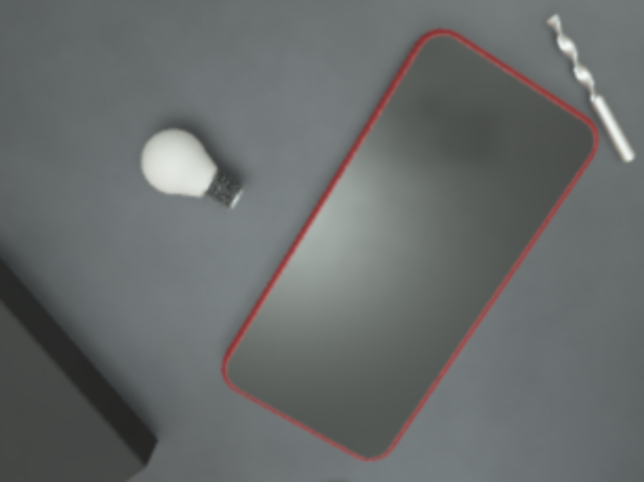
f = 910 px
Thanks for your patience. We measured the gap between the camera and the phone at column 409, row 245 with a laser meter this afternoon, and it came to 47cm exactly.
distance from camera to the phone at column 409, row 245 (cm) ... 47
